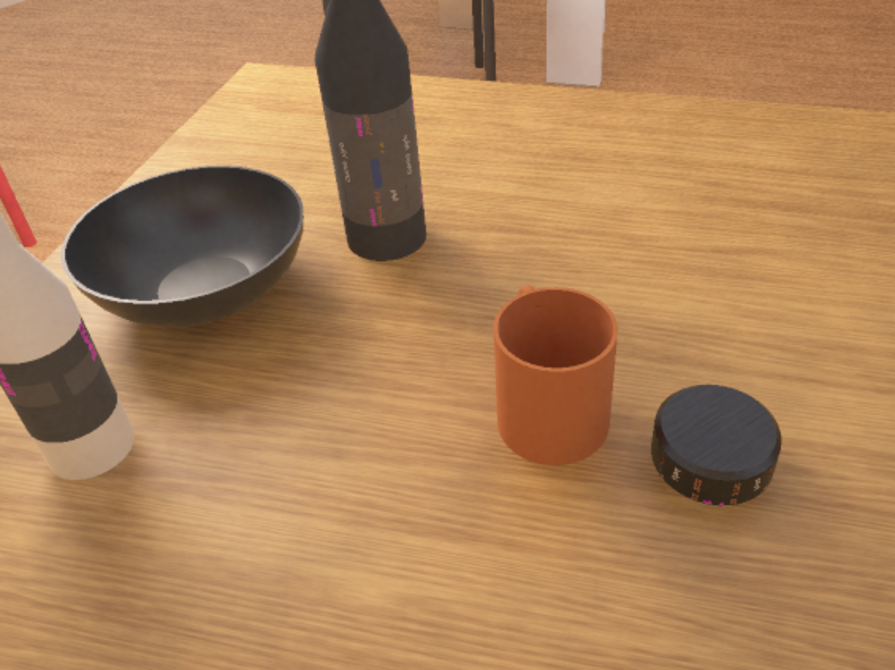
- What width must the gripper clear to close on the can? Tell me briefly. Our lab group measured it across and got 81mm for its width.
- 81mm wide.
